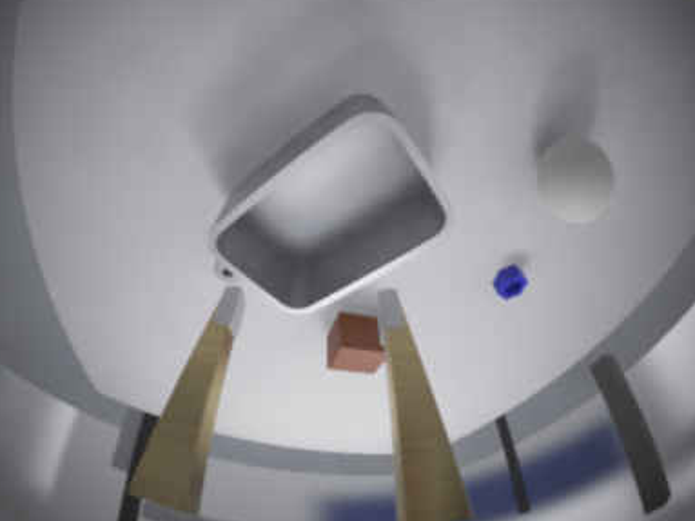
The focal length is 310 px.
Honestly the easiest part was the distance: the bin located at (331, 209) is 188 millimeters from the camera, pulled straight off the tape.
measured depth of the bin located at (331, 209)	188 millimeters
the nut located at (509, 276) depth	227 millimeters
